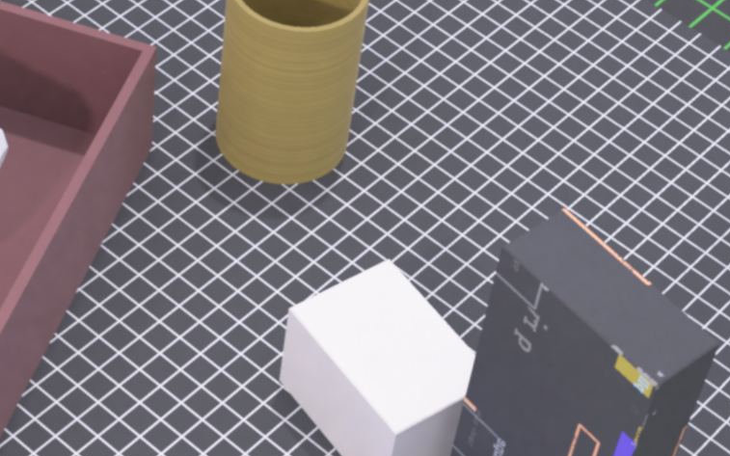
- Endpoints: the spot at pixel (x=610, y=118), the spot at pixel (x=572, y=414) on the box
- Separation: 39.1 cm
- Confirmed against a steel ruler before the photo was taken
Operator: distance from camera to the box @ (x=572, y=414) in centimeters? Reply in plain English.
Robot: 99.1 cm from the camera.
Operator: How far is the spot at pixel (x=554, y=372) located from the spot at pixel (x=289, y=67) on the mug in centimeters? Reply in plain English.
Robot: Straight line: 29.7 cm.
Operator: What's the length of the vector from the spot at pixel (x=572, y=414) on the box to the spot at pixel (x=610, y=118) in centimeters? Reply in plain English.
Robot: The stated value is 39.1 cm.
